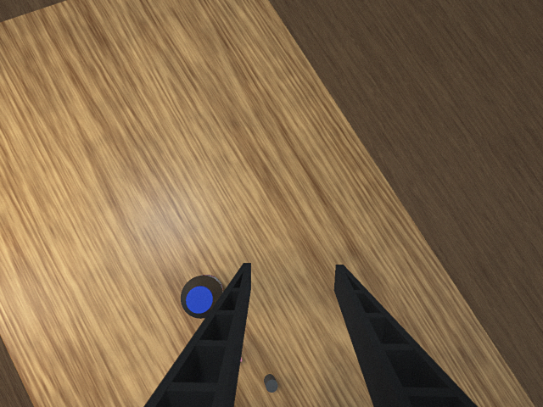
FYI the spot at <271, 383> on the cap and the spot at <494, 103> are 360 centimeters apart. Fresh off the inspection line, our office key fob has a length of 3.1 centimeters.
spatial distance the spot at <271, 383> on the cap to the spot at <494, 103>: 360 centimeters
